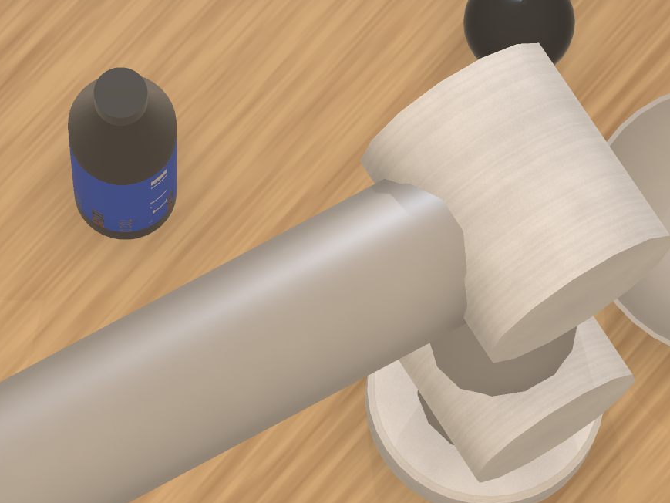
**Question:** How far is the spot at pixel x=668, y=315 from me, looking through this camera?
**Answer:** ~7 ft.

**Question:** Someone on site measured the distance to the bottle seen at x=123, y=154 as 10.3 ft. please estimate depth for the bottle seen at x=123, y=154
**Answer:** 10.3 ft.

